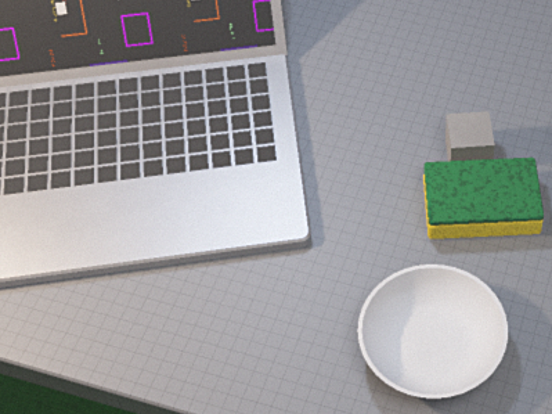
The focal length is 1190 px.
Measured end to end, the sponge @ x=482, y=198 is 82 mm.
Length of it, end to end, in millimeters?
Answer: 82 mm.
